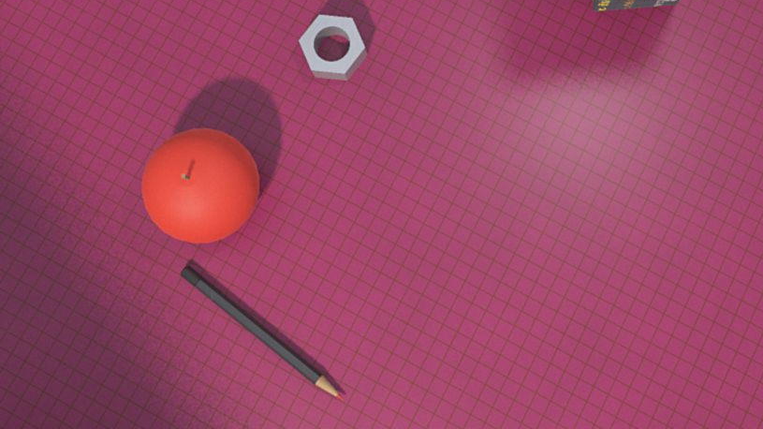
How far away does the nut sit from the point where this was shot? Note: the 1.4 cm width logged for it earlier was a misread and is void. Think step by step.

Actual span ≈ 3.8 cm
Edge pixels: (307, 58), (360, 36)
Span in the image = √((360 − 307)² + (58 − 36)²) = 57 px
Focal length ≈ 990 px
Distance from the camera = focal length × actual span / span in the image = 990 × 3.8 / 57 = 66.0 cm
